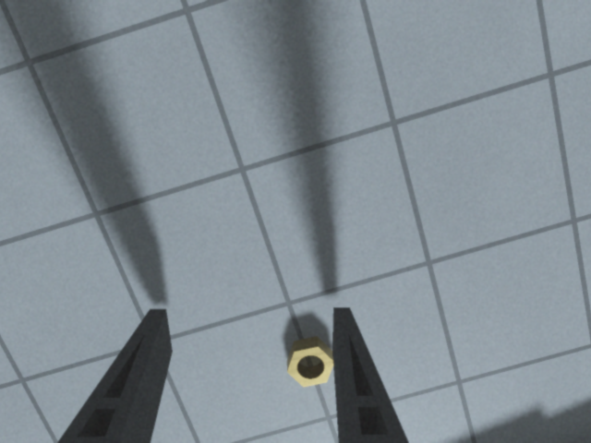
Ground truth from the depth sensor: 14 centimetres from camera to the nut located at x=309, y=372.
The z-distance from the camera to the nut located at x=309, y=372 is 14 centimetres.
